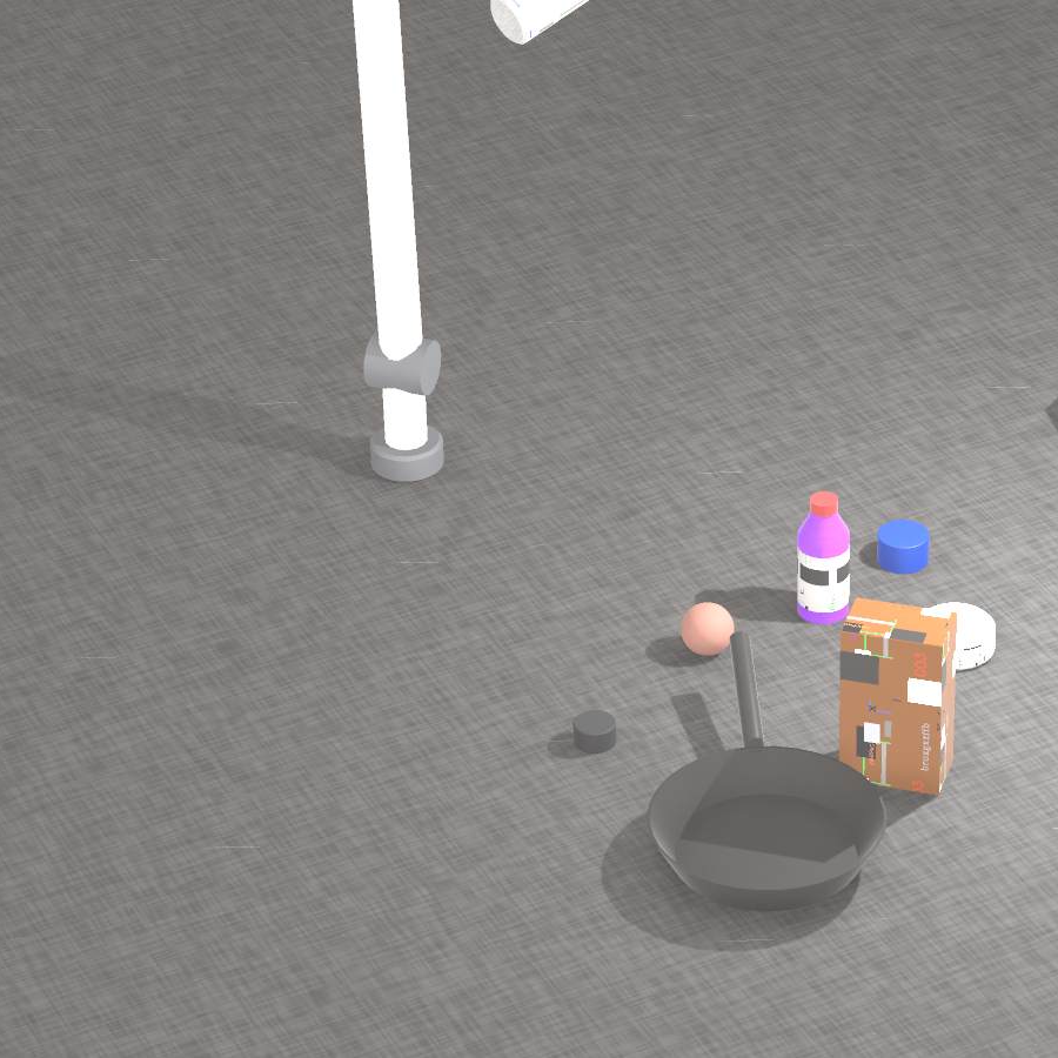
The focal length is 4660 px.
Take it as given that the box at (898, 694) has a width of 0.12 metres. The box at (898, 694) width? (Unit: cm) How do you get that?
Physical size = 12.0 cm (as stated)
There's nothing to calculate: the width is 12.0 cm.
